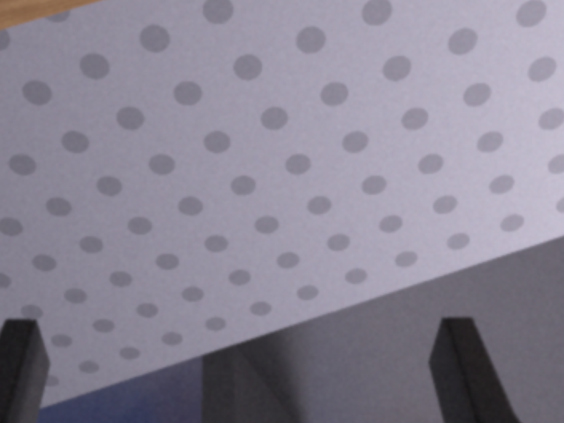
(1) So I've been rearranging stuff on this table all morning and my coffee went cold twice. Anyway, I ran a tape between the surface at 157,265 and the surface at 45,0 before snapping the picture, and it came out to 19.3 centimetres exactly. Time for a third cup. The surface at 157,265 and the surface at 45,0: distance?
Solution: 19.3 centimetres
